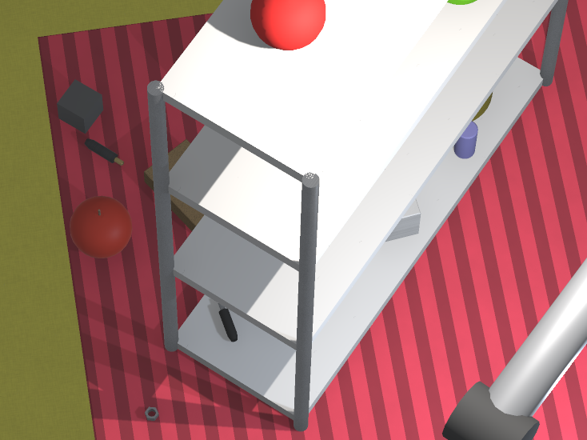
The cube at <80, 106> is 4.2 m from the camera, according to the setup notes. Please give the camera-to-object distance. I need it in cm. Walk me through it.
Distance from the camera = 420.0 cm (as stated)
There's nothing to calculate: the depth is 420.0 cm.
